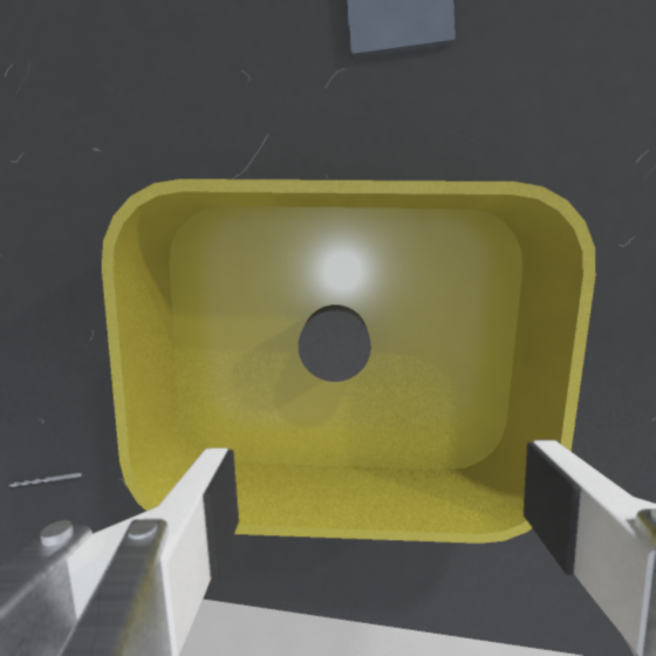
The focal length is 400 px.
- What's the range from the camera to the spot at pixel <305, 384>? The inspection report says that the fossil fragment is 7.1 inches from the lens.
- ~10.1 inches
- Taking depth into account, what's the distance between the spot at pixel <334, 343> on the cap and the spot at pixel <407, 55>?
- ~6.4 inches
